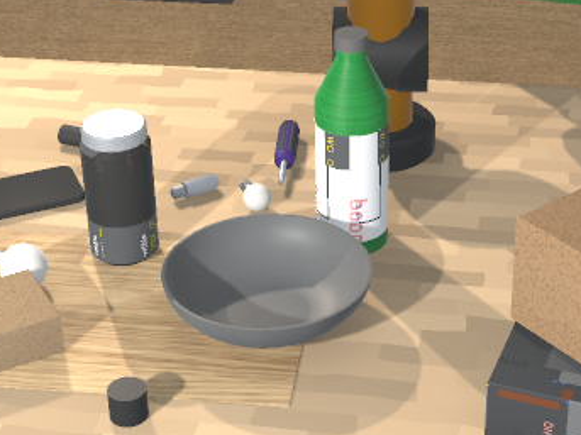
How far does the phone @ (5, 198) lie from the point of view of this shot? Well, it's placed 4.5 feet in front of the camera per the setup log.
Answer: 4.5 feet
